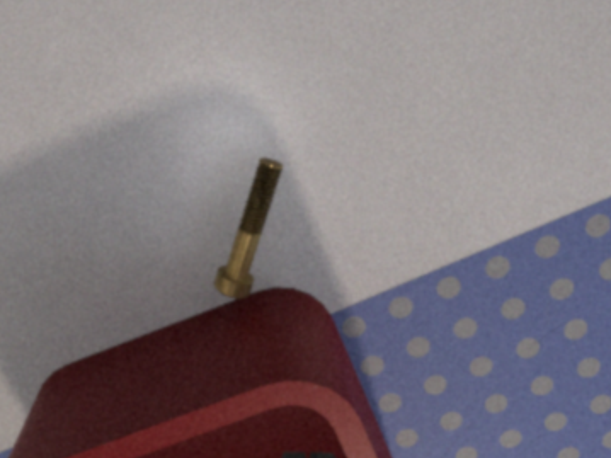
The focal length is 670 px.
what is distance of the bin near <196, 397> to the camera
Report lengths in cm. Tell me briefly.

The camera sees the bin near <196, 397> at a depth of 18.2 cm.

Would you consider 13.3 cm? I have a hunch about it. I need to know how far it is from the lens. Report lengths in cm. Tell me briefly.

The depth of the bin near <196, 397> is 18.2 cm.

